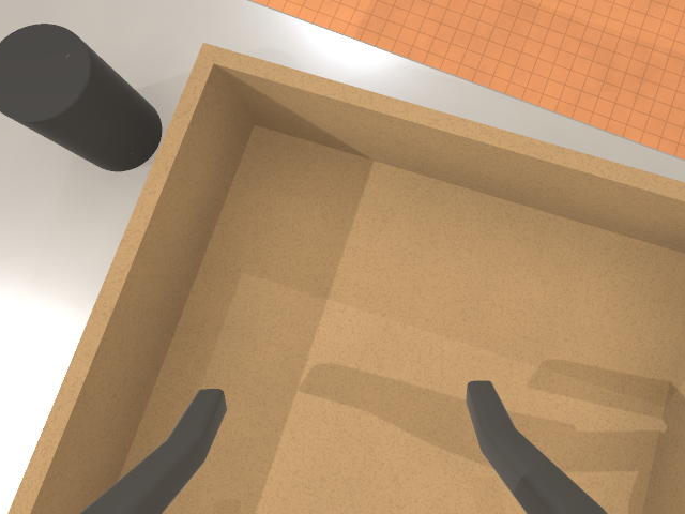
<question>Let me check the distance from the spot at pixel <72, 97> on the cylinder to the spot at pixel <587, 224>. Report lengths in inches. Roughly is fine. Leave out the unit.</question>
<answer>8</answer>
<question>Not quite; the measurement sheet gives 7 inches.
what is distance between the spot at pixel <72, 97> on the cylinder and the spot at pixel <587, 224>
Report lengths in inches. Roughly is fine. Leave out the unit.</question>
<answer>7</answer>
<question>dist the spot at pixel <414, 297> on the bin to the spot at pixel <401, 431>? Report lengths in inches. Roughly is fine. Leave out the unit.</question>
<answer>2</answer>
